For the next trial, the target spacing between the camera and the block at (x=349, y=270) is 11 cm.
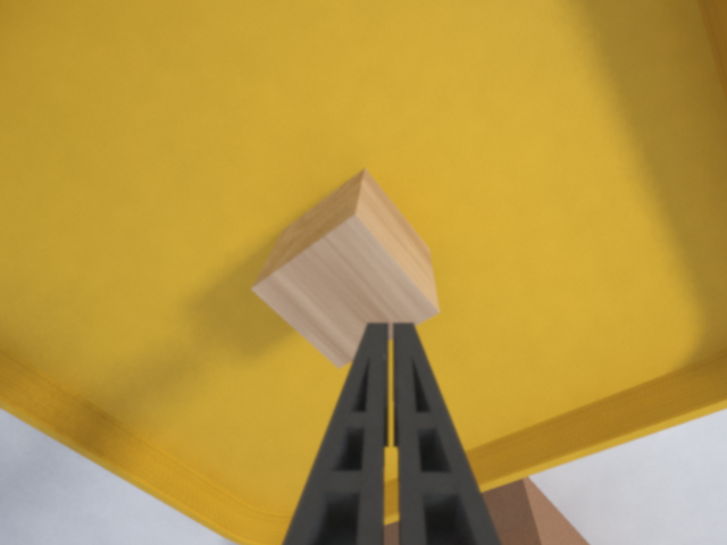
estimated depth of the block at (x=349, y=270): 12 cm
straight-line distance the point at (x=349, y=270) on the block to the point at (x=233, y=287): 8 cm
